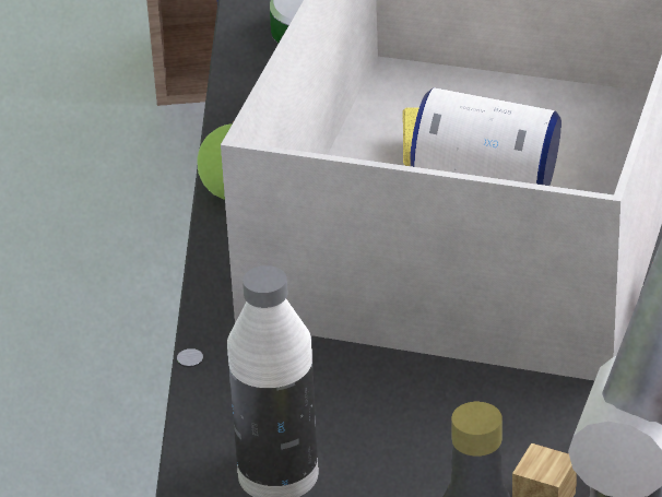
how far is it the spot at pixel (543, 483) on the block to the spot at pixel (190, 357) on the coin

0.32 m

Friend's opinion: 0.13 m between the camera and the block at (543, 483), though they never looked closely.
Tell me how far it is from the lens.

1.65 m

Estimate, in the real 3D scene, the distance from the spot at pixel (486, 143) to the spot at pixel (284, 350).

0.35 m

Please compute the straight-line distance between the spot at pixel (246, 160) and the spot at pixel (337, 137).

0.3 m

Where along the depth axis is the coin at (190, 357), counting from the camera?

1.83 m

